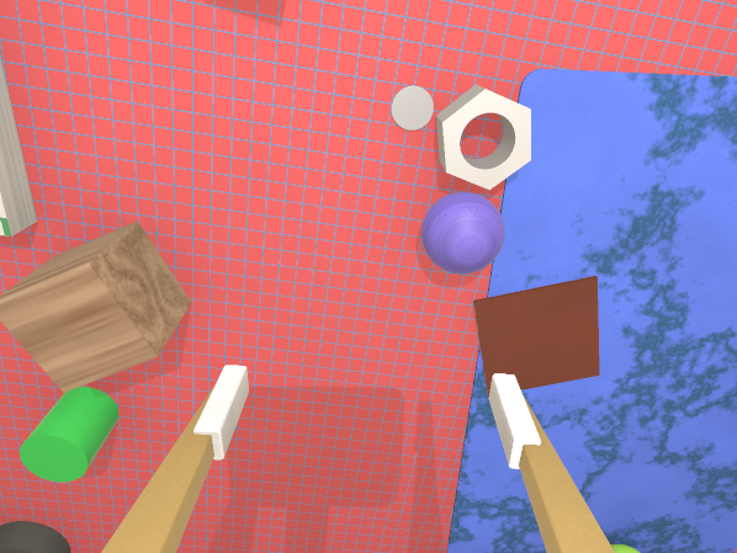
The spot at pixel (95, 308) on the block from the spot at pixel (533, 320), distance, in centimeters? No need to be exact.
~22 cm
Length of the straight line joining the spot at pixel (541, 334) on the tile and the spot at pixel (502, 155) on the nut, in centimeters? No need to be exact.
~11 cm
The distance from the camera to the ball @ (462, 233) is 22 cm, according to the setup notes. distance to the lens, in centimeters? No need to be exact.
22 cm
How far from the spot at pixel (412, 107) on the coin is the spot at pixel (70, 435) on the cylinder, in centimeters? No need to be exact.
~25 cm
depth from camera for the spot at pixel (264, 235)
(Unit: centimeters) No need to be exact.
~26 cm
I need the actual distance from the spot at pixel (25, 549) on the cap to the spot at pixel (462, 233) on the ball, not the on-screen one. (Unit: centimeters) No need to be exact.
~36 cm
